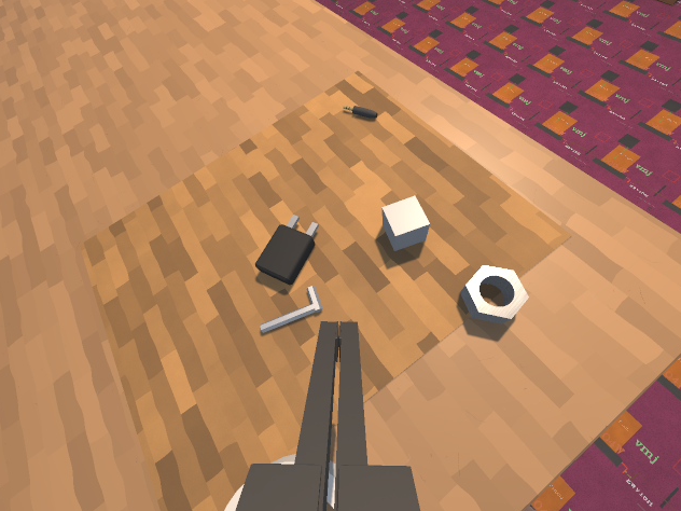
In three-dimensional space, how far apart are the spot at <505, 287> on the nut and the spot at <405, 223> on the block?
approx 9.3 centimeters
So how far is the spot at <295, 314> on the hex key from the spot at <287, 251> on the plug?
Roughly 5.6 centimeters in a straight line.
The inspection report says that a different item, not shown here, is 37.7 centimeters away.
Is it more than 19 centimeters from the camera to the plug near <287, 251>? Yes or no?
yes
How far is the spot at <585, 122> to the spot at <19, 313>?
Just about 167.8 centimeters.
